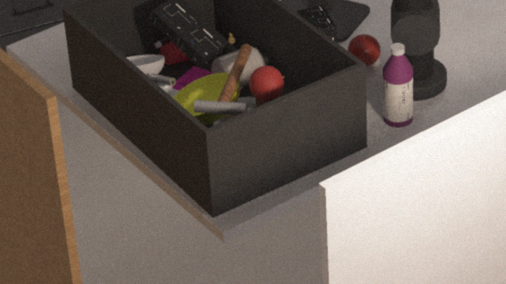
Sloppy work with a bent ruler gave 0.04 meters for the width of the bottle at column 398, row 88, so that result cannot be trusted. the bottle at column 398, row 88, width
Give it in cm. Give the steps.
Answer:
Depth ≈ 394.3 cm
Opposite edges: (383, 85), (412, 85)
Size in the image = 412 - 383 = 29 px
Focal length ≈ 1810 px
Real size = depth * size in the image / focal length = 394.3 * 29 / 1810 = 6.3 cm
